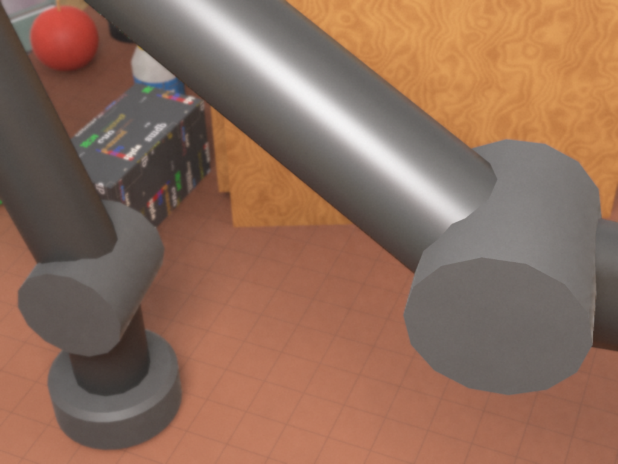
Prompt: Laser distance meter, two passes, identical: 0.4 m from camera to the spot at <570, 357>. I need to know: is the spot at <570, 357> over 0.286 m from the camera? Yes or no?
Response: Yes

